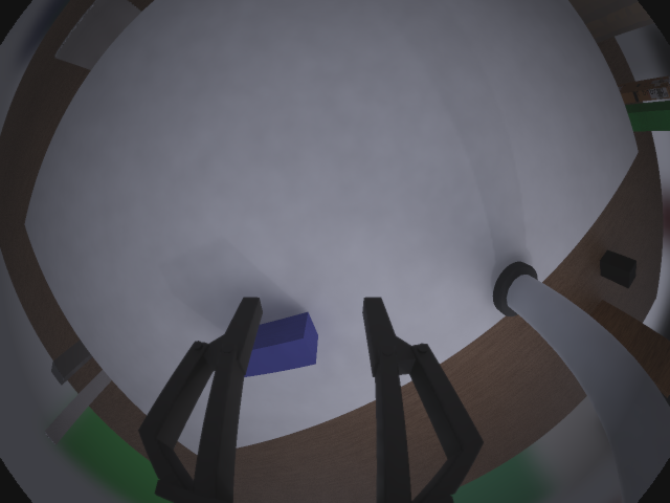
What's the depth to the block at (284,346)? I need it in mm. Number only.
267
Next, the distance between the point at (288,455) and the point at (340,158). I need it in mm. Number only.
2554
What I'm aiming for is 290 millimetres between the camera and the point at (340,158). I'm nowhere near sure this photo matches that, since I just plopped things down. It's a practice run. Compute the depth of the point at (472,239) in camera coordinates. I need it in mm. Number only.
304
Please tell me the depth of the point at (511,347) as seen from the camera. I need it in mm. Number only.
1448
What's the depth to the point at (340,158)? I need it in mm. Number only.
277
